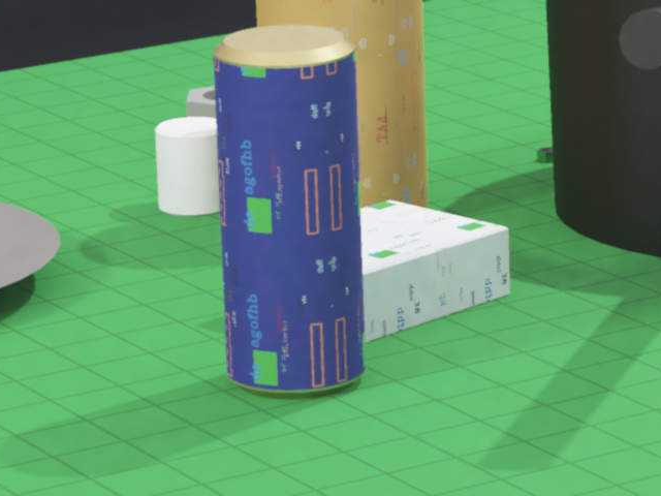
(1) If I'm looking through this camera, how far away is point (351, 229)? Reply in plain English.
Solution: Point (351, 229) sits about 1.5 meters away.
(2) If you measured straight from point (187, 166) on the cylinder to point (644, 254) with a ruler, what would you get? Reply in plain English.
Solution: approx 0.2 meters
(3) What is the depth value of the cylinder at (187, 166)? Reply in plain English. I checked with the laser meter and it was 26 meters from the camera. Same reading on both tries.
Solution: I think there's been a mix-up: it looks like 1.7 meters, not 26 meters.
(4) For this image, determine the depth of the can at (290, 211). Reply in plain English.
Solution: Somewhere near 1.5 meters.
